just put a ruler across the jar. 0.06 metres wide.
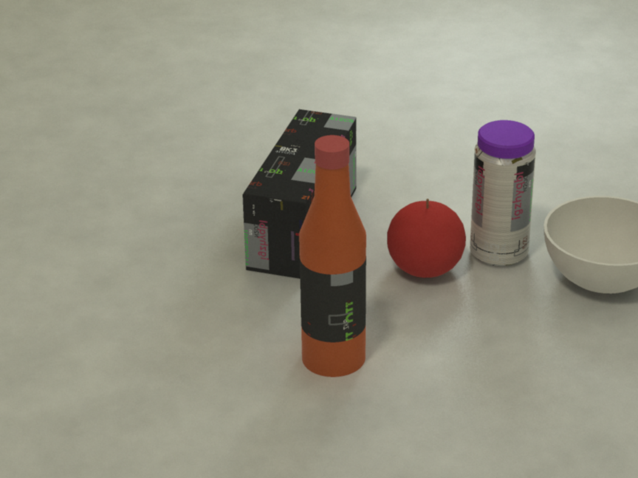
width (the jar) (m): 0.06
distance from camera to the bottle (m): 1.38
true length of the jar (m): 0.15
